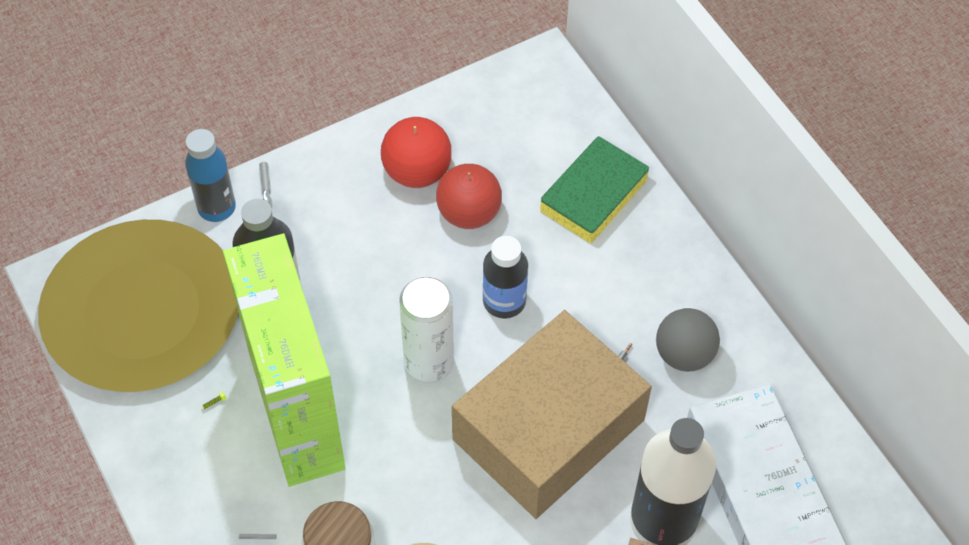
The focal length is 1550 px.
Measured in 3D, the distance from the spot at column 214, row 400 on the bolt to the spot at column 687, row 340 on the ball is 49 cm.
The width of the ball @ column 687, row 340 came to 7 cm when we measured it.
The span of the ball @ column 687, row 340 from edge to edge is 7 cm.
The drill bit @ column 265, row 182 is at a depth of 188 cm.
